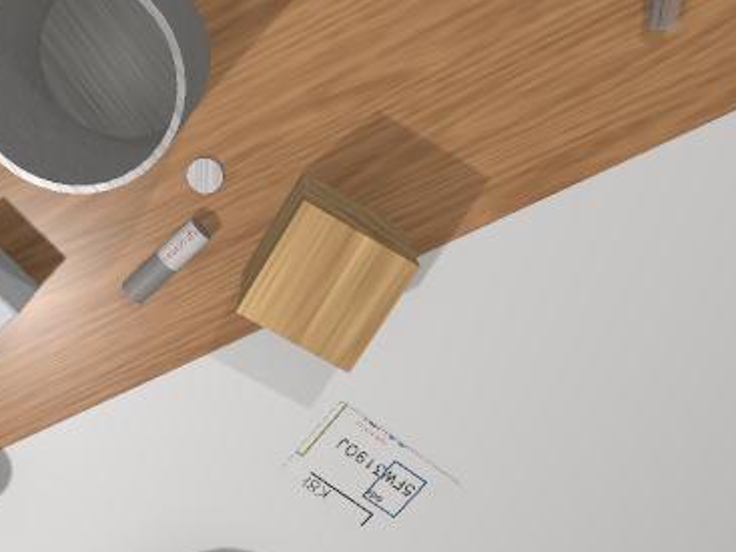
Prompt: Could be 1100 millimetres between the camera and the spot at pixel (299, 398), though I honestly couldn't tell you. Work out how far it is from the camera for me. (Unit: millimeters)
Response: about 484 millimetres

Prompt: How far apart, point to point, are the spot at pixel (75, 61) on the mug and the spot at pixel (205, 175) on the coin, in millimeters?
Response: about 81 millimetres

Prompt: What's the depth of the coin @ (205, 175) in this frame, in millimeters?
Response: about 439 millimetres

